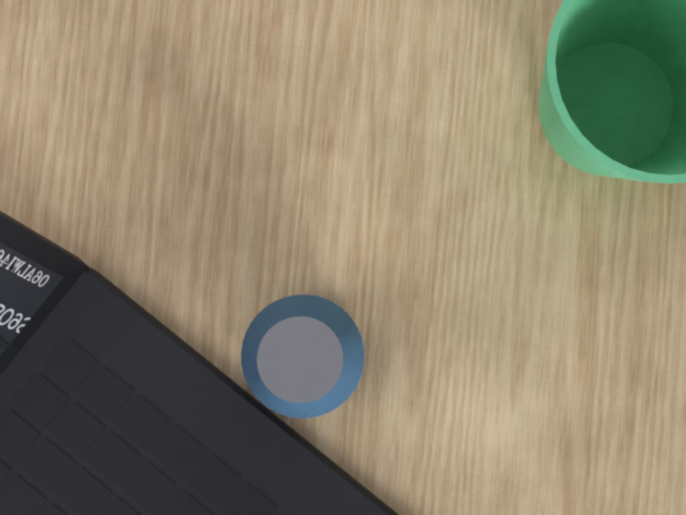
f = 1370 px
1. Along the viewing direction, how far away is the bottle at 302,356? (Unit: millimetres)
~477 millimetres
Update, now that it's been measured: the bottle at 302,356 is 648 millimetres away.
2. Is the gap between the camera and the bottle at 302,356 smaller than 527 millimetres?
no
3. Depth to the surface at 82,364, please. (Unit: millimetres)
~772 millimetres
